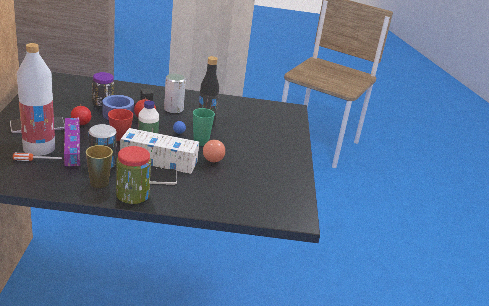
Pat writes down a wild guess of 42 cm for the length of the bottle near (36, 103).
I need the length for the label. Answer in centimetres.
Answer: It's about 32 cm long.
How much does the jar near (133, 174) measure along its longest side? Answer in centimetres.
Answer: My estimate is 15 cm.
